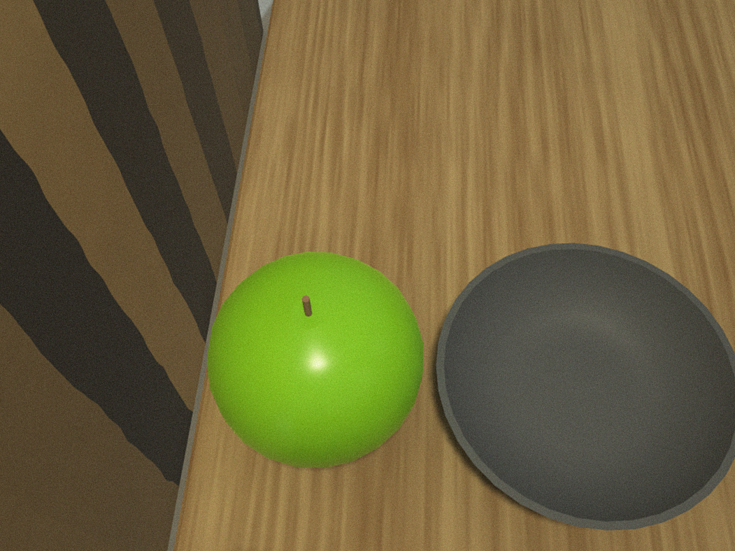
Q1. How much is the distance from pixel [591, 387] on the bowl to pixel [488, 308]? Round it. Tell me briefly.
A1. Pixel [591, 387] on the bowl and pixel [488, 308] are 0.05 m apart.

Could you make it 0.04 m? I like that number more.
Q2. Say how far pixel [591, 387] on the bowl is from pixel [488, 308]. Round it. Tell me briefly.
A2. The vector from pixel [591, 387] on the bowl to pixel [488, 308] has a length of 0.05 m.

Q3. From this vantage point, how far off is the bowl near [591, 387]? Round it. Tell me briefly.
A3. The distance between the lens and the bowl near [591, 387] is 0.3 m.

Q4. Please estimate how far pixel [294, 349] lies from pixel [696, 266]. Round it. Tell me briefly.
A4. The Euclidean distance from pixel [294, 349] to pixel [696, 266] measures 0.2 m.

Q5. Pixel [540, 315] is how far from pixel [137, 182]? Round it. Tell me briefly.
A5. Taking depth into account, pixel [137, 182] and pixel [540, 315] are 0.57 m apart.

